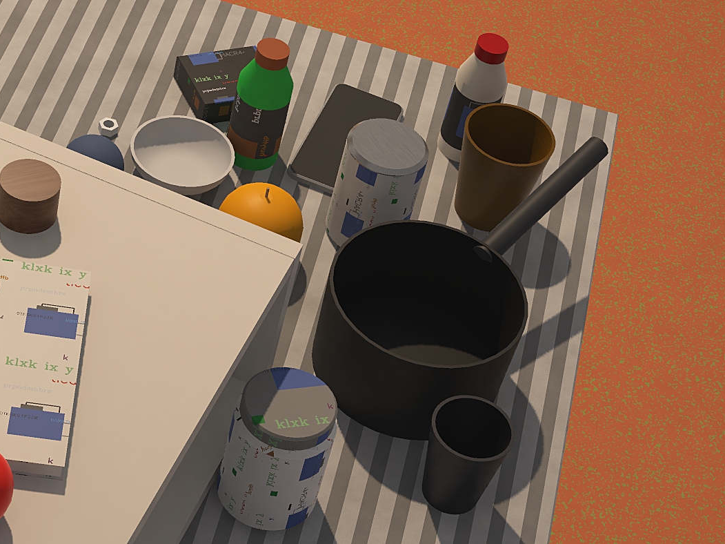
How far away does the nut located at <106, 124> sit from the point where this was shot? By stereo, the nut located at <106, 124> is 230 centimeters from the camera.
230 centimeters
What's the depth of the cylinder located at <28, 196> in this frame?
approx. 184 centimeters
